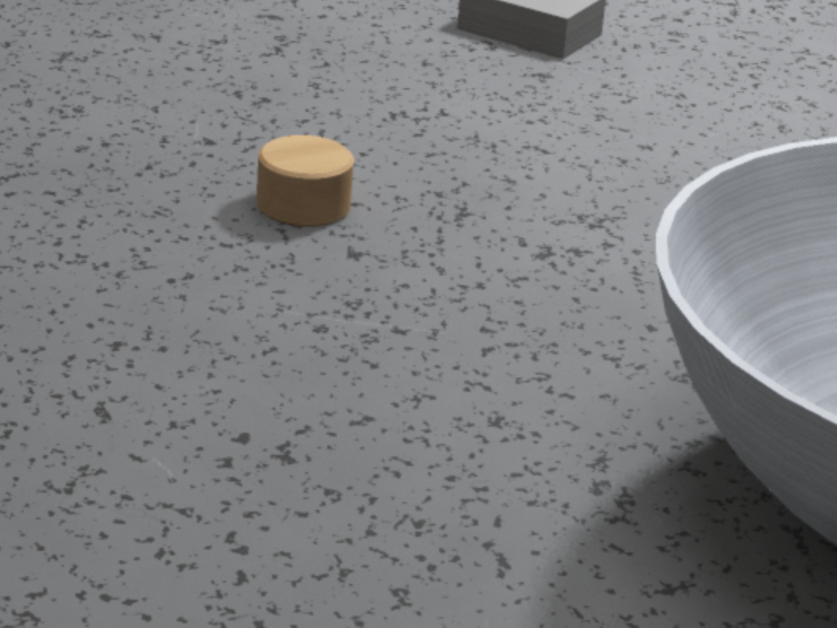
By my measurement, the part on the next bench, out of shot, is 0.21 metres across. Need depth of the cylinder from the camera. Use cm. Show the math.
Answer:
Actual size ≈ 3.2 cm
Edges: (257, 181), (351, 181)
Size in the image = 351 - 257 = 94 px
Focal length ≈ 2070 px
Distance = focal length * actual size / size in the image = 2070 * 3.2 / 94 = 70.5 cm
